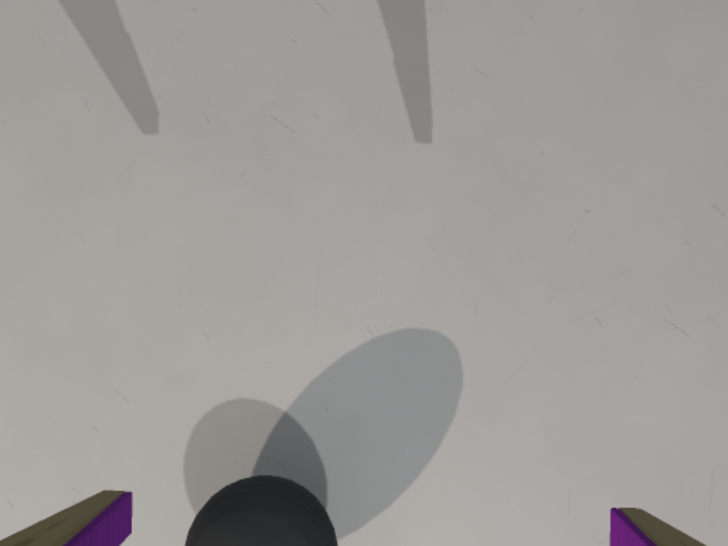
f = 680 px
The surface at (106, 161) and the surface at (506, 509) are 21.9 centimetres apart.
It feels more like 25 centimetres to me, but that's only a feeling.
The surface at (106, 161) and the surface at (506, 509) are 21.9 centimetres apart.
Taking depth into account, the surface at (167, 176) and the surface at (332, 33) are 9 centimetres apart.
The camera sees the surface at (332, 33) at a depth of 28 centimetres.
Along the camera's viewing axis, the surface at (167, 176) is 28.2 centimetres out.
